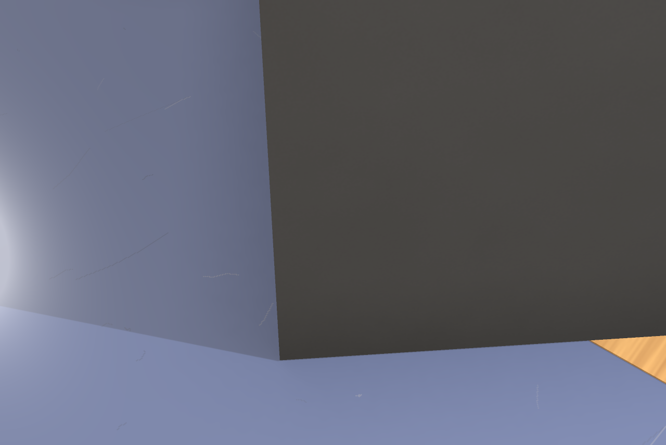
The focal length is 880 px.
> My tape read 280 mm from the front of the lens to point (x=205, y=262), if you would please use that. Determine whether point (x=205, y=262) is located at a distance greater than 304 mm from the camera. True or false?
false
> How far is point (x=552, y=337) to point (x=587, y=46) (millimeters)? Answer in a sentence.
The straight-line distance between point (x=552, y=337) and point (x=587, y=46) is 101 mm.
